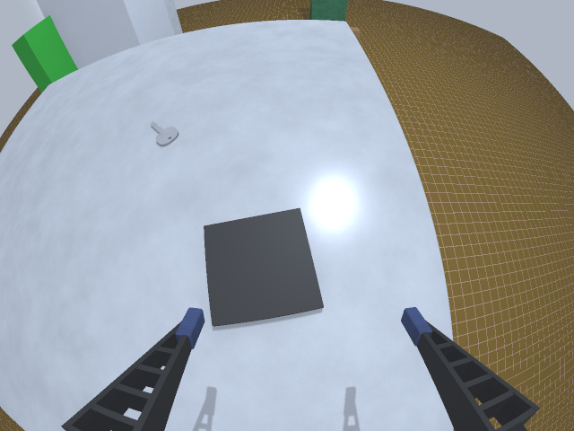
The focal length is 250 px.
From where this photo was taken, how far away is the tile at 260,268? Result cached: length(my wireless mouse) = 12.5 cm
18.2 cm
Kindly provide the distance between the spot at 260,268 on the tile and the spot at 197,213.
7.9 cm
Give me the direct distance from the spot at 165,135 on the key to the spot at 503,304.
137.6 cm
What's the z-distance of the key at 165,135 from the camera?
26 cm
